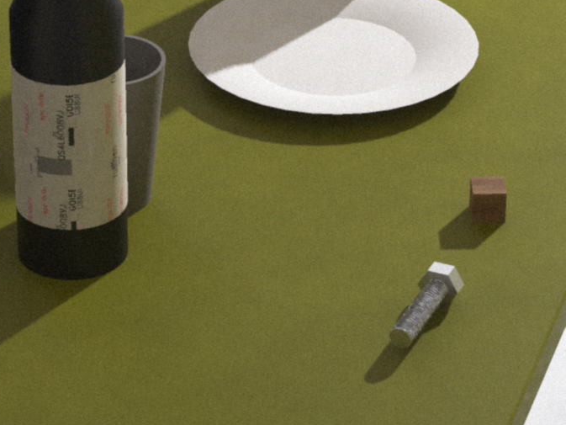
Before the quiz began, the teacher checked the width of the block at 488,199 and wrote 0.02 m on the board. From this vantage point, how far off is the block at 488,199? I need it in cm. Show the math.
Physical size ≈ 2.0 cm, as given
Edge pixels: (469, 199), (505, 199)
Apparent size = 505 - 469 = 36 px
Focal length ≈ 3280 px
Depth = focal length · physical size / apparent size = 3280 · 2.0 / 36 = 182.2 cm
